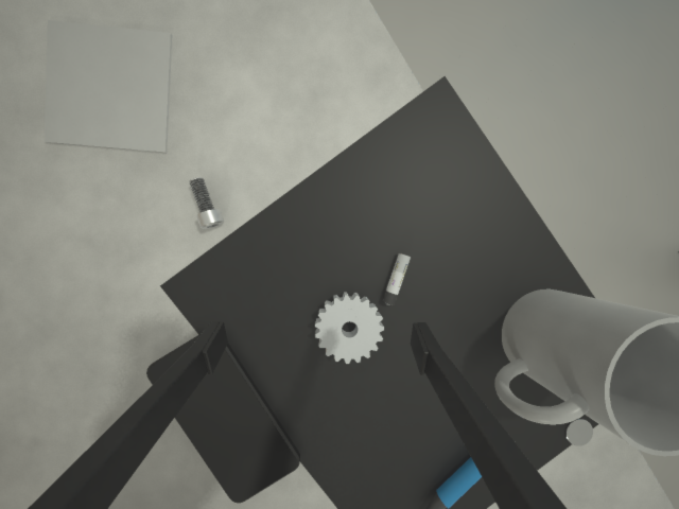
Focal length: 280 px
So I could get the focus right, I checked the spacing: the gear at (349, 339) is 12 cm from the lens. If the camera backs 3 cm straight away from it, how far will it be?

15 cm.

